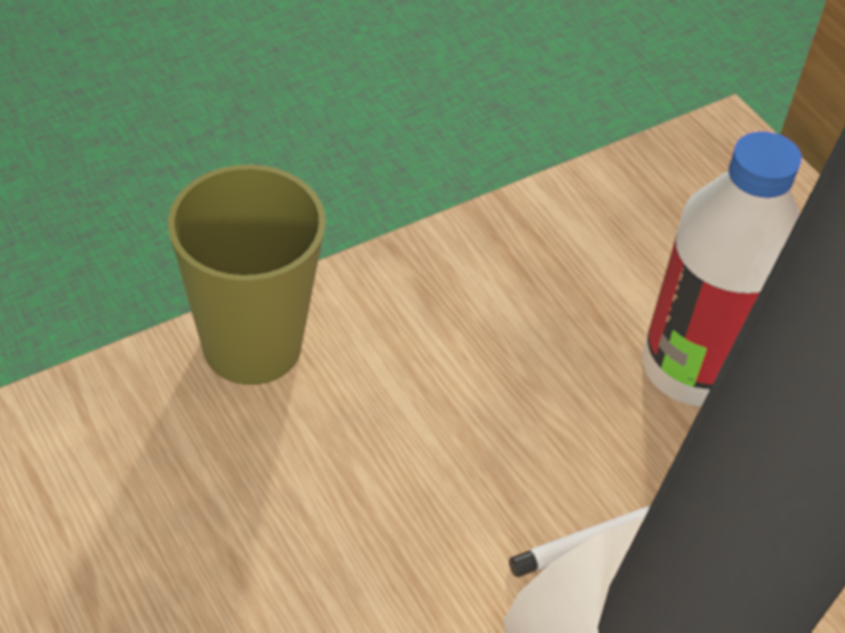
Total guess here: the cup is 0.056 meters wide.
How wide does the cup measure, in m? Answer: 0.068 meters
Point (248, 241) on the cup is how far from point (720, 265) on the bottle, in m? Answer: 0.239 meters
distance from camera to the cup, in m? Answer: 0.771 meters
